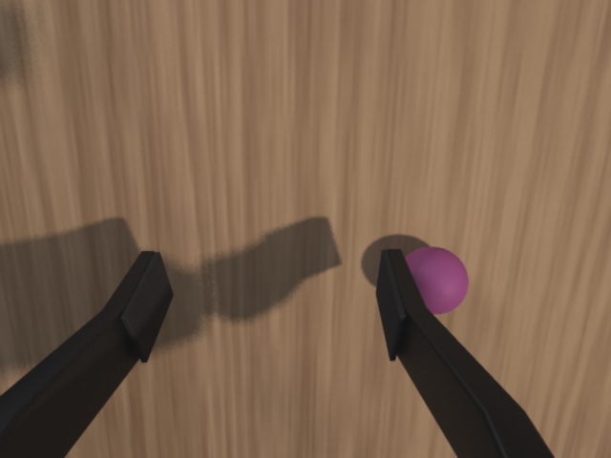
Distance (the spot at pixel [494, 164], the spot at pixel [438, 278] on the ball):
58 millimetres
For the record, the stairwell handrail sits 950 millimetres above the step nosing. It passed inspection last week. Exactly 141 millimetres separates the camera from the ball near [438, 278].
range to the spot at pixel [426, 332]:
101 millimetres
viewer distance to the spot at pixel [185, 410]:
189 millimetres
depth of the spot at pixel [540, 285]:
170 millimetres
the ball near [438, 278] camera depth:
141 millimetres
